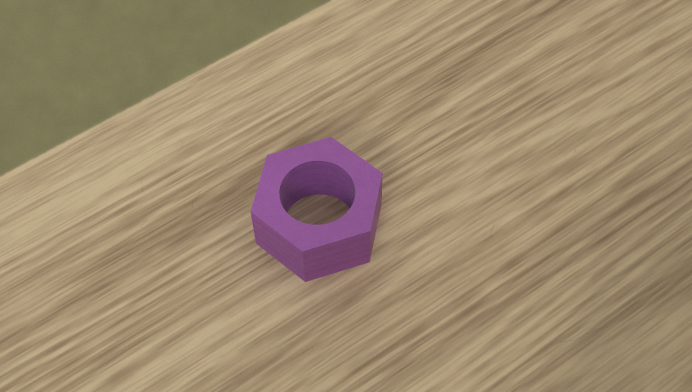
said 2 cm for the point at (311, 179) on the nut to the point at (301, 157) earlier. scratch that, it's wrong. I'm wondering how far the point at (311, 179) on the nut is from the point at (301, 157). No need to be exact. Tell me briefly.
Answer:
About 1 cm, straight-line.
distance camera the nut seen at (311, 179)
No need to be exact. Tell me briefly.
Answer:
Its depth is about 28 cm.
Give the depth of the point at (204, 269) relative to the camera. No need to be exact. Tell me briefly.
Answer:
Somewhere near 28 cm.
